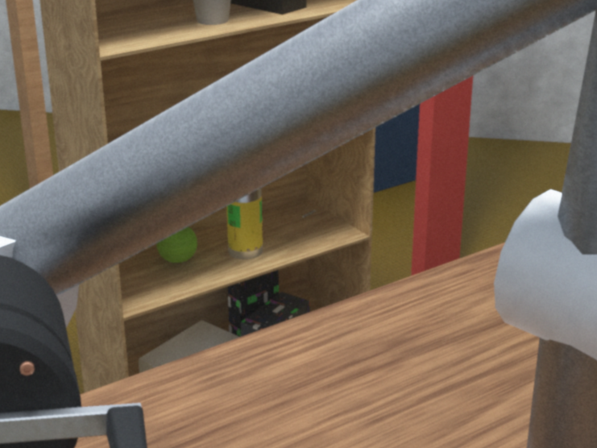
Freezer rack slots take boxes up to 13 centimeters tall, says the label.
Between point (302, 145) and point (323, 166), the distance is 148 centimeters.
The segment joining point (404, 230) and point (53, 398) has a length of 250.4 centimeters.
